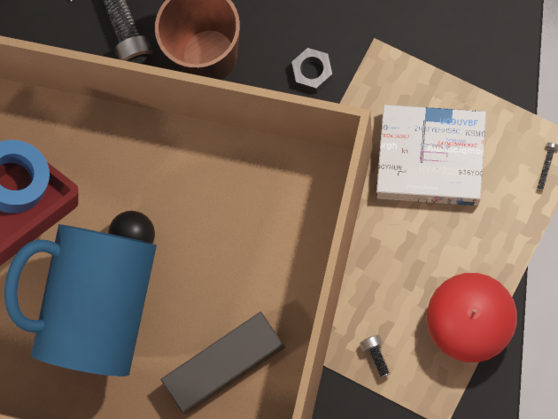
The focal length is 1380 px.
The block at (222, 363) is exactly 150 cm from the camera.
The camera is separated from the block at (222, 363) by 150 cm.
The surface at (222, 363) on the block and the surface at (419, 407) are 22 cm apart.
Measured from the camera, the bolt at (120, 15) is 160 cm away.
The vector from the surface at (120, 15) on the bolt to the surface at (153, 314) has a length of 35 cm.
